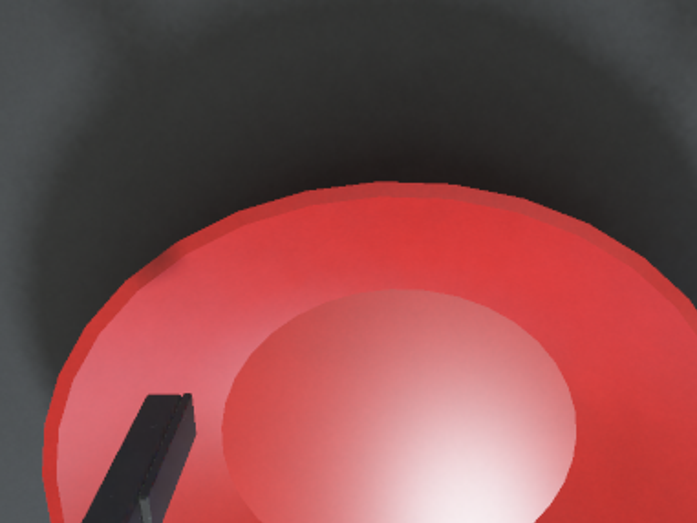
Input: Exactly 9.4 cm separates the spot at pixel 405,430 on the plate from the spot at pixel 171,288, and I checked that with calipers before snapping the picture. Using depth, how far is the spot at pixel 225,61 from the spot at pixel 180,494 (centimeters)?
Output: 14.2
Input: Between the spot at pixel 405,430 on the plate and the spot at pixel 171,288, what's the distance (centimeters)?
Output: 9.4
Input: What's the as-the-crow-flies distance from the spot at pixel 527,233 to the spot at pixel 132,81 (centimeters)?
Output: 11.4
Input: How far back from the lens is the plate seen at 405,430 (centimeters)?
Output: 26.1
